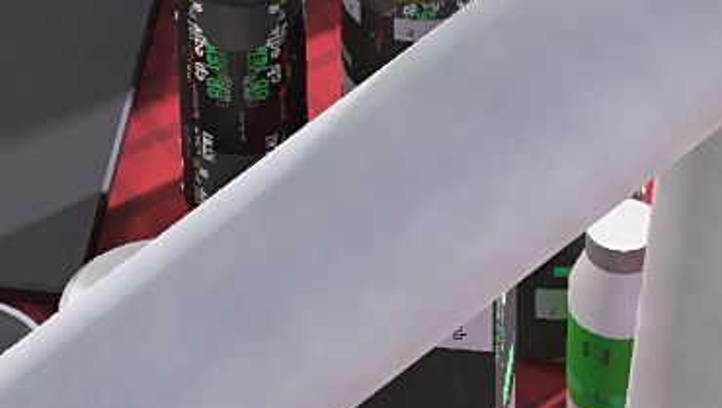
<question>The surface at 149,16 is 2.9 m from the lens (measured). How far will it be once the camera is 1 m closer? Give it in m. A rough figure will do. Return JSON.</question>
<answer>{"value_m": 1.9}</answer>
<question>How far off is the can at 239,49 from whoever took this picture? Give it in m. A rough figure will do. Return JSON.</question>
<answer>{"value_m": 2.7}</answer>
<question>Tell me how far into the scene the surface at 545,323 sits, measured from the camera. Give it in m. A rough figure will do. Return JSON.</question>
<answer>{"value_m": 2.7}</answer>
